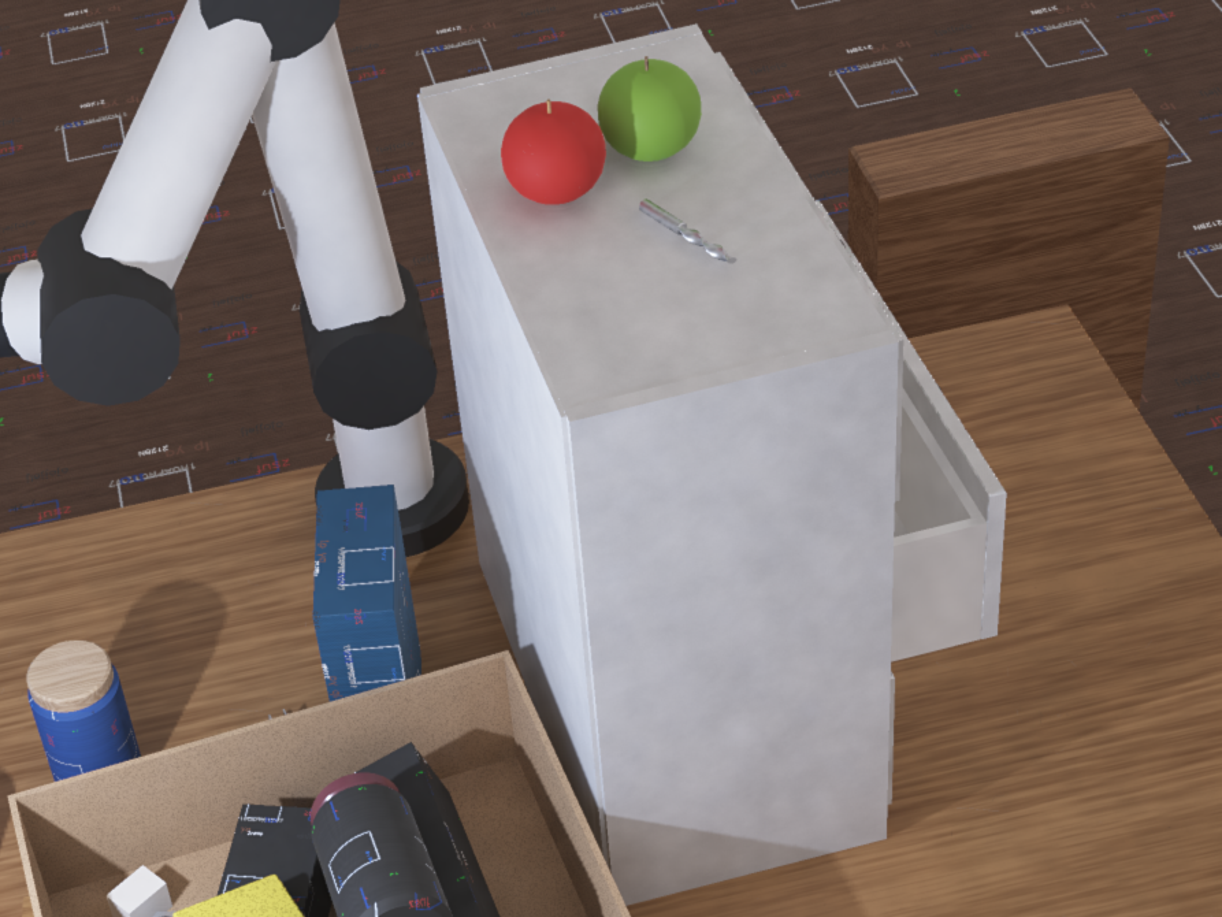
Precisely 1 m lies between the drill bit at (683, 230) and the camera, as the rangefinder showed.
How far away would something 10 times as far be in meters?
10 m
